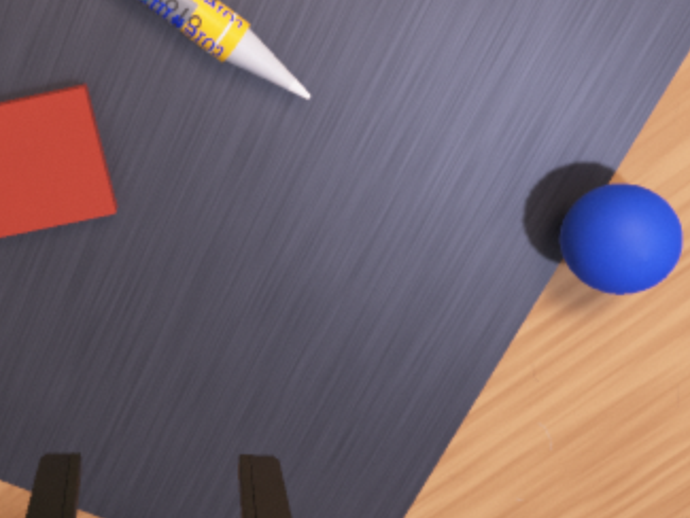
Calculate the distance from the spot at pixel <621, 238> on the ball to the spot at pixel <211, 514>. approx. 21.1 cm
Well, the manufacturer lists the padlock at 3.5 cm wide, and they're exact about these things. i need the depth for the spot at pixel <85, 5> approx. 33.4 cm
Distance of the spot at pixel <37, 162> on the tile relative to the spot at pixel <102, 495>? approx. 15.9 cm
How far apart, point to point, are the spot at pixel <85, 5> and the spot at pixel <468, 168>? approx. 16.3 cm
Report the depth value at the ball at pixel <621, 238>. approx. 35.7 cm
